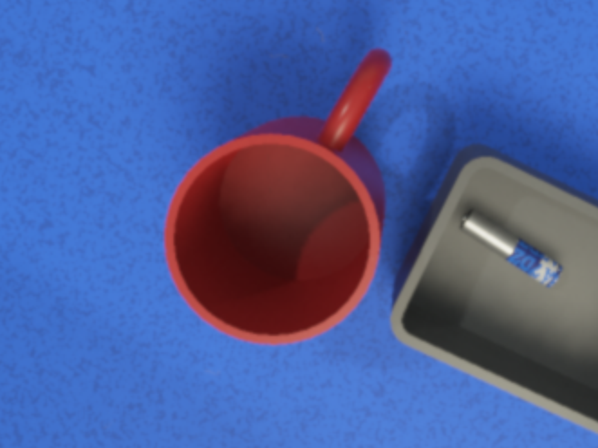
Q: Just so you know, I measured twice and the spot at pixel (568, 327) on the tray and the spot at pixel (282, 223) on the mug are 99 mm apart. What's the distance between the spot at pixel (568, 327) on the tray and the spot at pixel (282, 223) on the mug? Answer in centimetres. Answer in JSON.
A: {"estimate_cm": 9.9}
